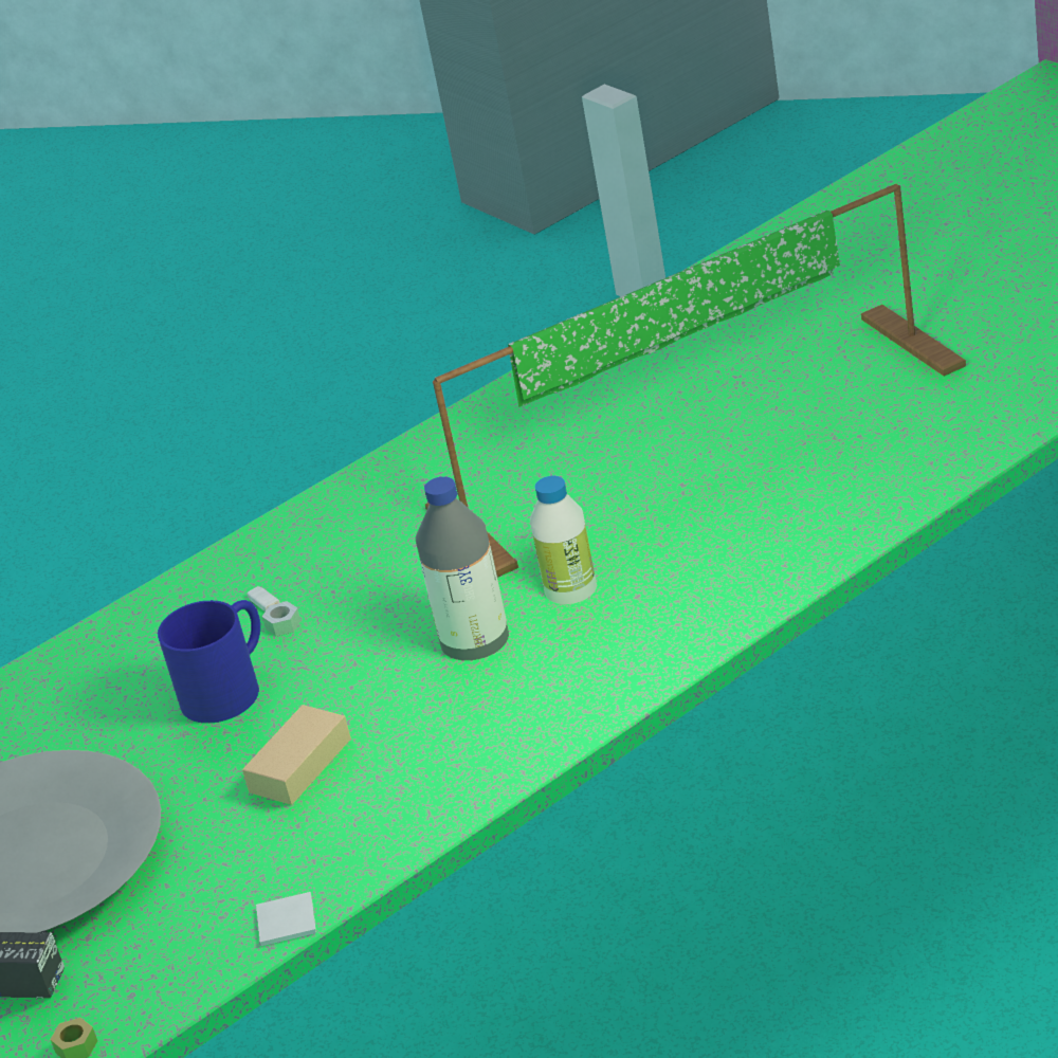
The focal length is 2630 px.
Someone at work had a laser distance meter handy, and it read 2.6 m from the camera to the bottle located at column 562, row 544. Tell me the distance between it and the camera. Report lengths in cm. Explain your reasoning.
Depth = 260.0 cm (given)
So the depth is 260.0 cm.
